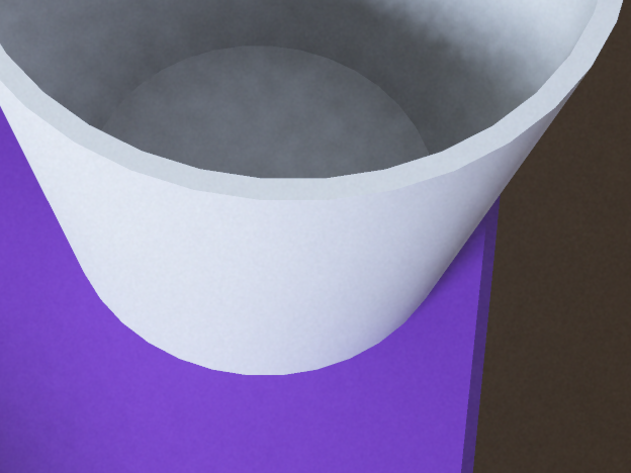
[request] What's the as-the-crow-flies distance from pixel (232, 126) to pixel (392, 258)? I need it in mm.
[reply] Approximately 69 millimetres
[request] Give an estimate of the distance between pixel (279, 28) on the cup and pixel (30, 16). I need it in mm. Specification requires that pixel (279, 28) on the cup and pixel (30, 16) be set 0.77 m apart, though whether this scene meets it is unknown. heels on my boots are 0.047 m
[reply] Approximately 57 millimetres
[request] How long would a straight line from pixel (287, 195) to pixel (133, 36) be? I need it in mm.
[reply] Approximately 93 millimetres
